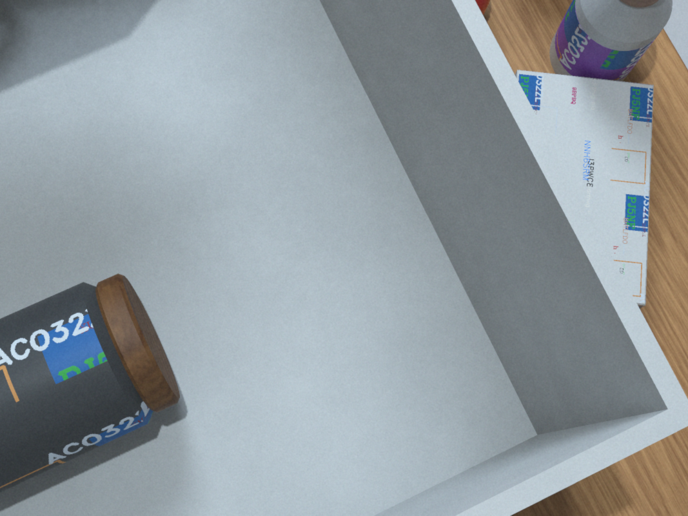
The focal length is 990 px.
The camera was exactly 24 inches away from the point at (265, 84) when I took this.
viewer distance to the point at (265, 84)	24 inches
